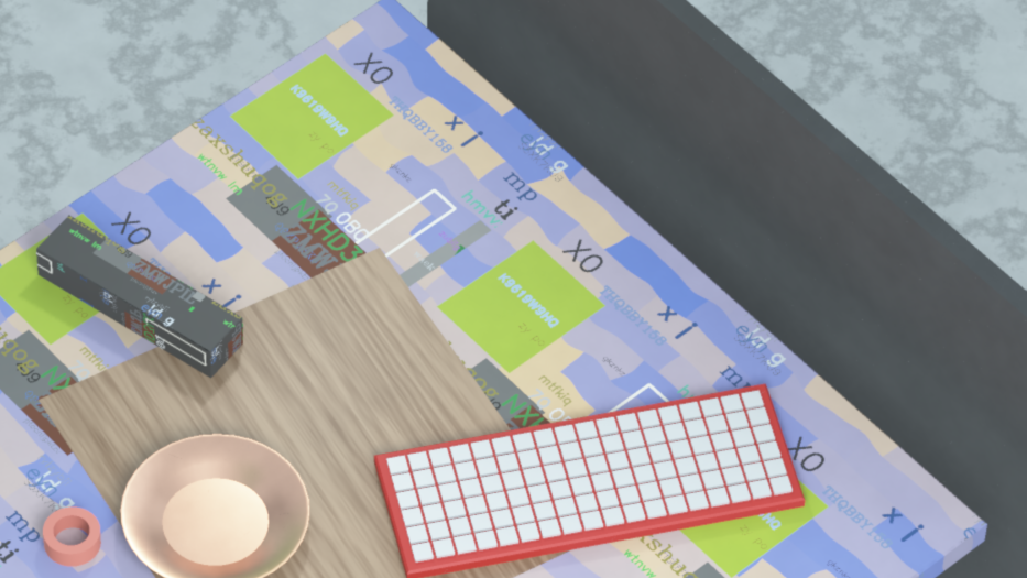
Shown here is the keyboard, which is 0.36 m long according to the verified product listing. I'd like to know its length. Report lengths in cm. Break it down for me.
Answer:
True size ≈ 36.0 cm, as given
Answer: 36.0 cm
